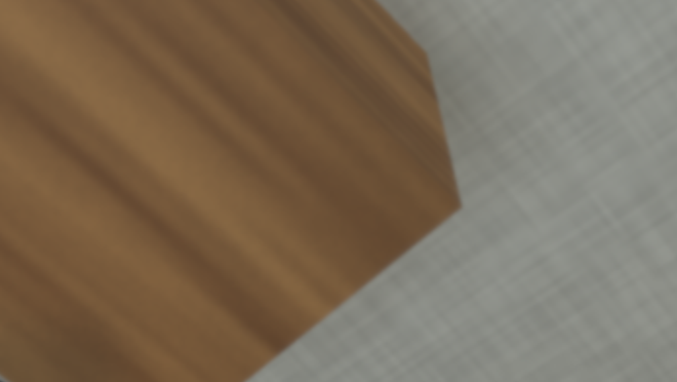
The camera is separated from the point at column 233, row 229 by 107mm.
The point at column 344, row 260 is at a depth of 108mm.
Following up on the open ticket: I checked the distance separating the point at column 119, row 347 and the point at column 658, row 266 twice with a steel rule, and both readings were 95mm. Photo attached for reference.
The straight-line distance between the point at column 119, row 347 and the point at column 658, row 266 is 95mm.
